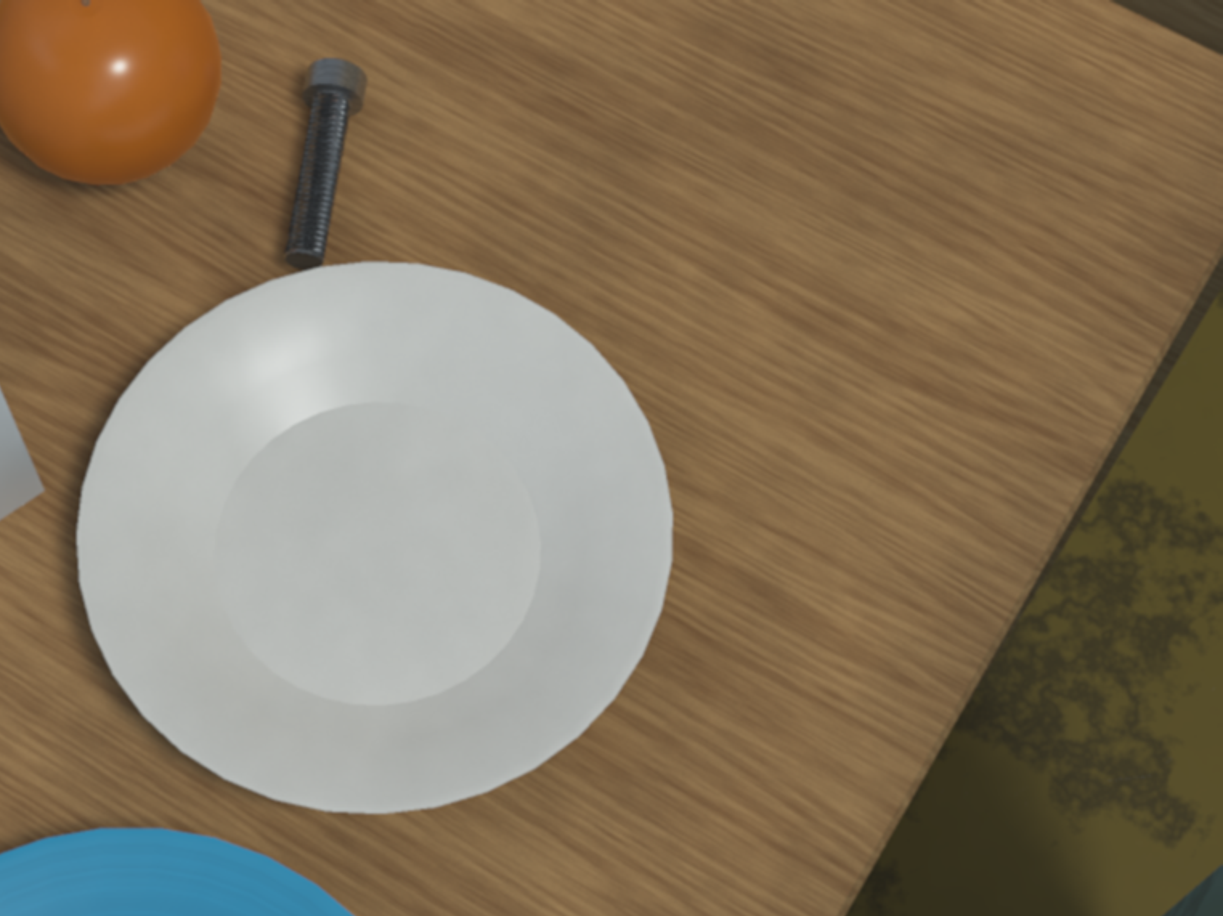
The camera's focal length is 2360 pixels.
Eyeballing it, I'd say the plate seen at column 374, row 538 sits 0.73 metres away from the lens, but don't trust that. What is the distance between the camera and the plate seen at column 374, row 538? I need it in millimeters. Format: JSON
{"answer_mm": 663}
